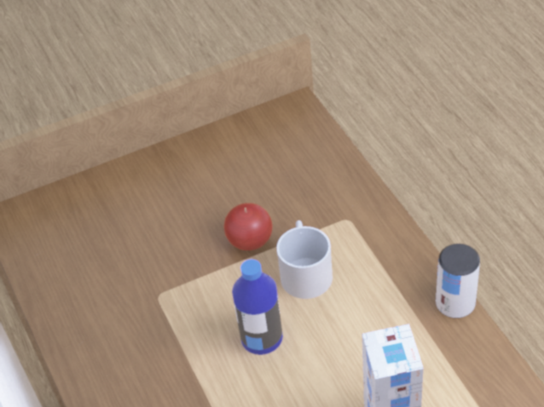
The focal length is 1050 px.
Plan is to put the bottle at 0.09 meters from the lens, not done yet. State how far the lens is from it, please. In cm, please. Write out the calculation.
Real size ≈ 6.4 cm
Endpoints: (235, 310), (278, 303)
Size in the image = √((278 − 235)² + (310 − 303)²) = 44 px
Depth = focal length × real size ÷ size in the image = 1050 × 6.4 ÷ 44 = 152.7 cm
